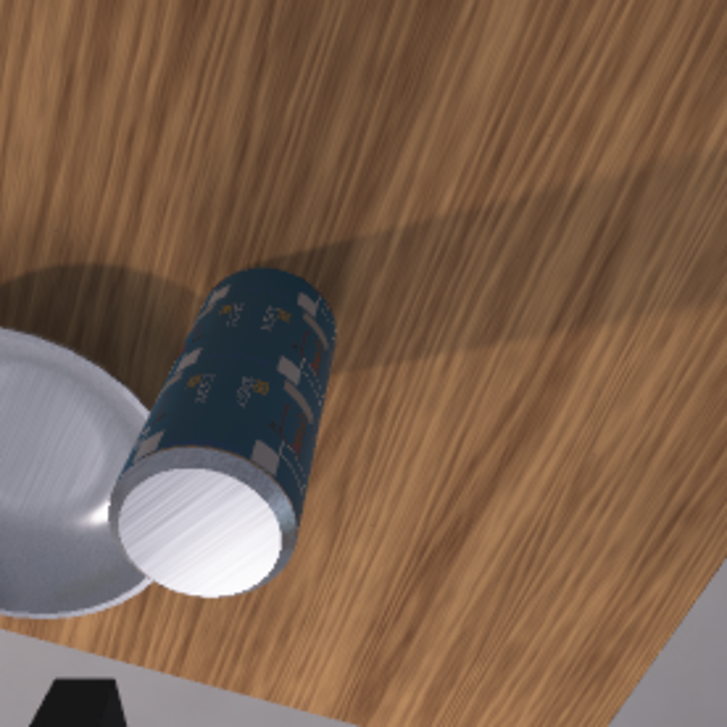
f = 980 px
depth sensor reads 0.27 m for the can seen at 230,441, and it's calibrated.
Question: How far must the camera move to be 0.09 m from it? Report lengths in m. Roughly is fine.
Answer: 0.18 m.

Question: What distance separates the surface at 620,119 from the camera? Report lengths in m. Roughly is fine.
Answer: Approx. 0.34 m.

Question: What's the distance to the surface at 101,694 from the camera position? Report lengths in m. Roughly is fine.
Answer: Approx. 0.12 m.

